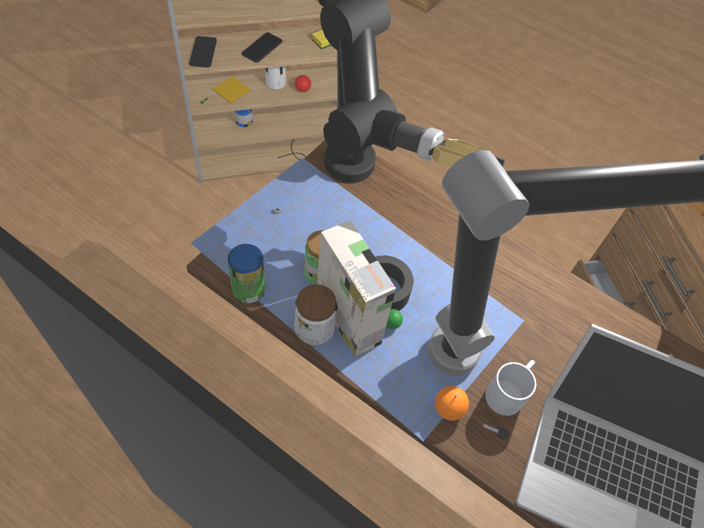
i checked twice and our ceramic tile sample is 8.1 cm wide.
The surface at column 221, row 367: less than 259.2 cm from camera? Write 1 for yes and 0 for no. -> 1
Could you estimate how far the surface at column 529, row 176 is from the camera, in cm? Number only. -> 81.2
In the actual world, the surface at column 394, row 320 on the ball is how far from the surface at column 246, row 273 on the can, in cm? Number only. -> 30
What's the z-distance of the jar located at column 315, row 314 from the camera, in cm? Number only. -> 118.2
